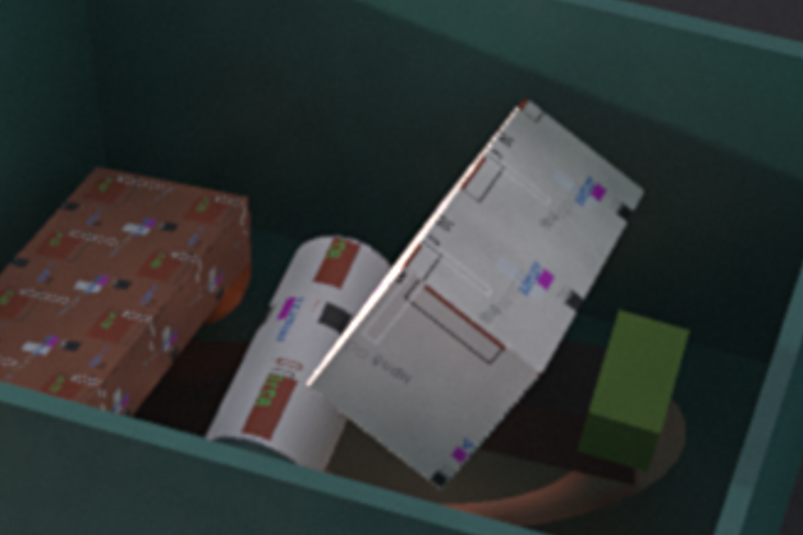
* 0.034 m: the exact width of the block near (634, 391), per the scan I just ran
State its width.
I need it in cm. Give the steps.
Actual span ≈ 3.4 cm, as given
So the width is 3.4 cm.
